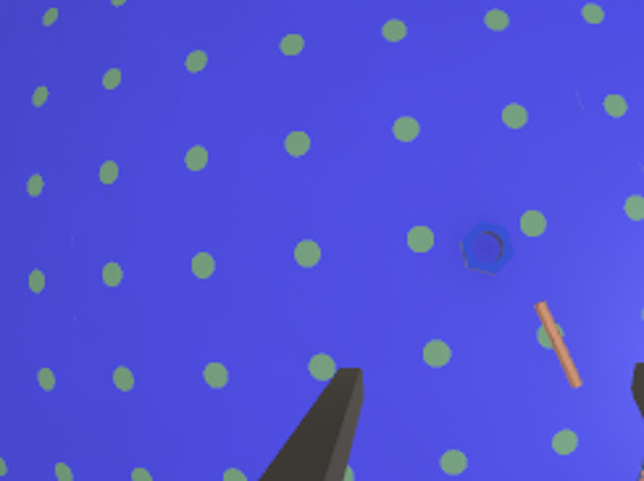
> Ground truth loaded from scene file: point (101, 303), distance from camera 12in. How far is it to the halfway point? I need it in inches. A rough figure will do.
6
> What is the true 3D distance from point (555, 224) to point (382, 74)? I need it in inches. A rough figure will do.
5
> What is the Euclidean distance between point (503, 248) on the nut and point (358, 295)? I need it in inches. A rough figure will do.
3
